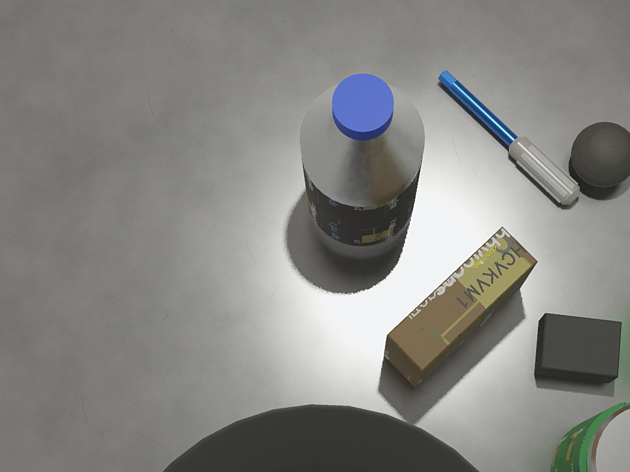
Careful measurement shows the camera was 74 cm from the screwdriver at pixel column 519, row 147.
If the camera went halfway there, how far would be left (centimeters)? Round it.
37 cm

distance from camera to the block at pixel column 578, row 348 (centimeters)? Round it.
70 cm

